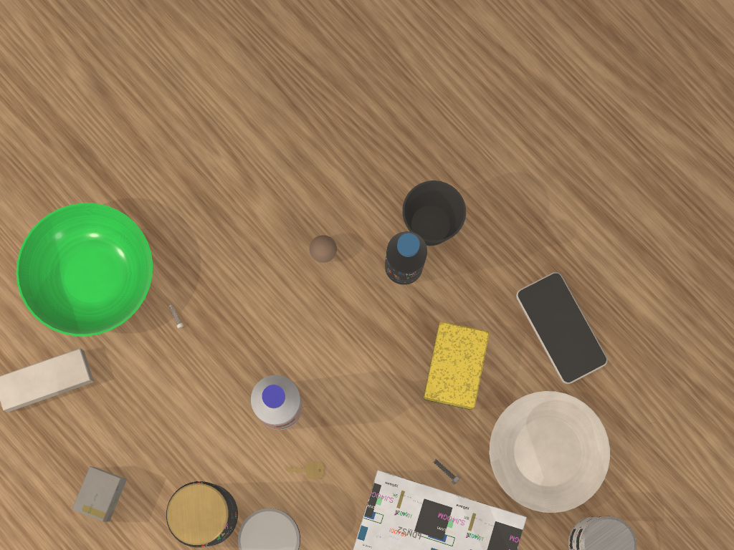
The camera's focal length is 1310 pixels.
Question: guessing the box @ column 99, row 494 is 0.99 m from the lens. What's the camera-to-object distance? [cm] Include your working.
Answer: True size ≈ 5.1 cm
Edge pixels: (81, 487), (116, 501)
Size in pixels = sqrt((116 - 81)^2 + (501 - 487)^2) = 38 px
Depth = focal length * true size / size in pixels = 1310 * 5.1 / 38 = 175.8 cm
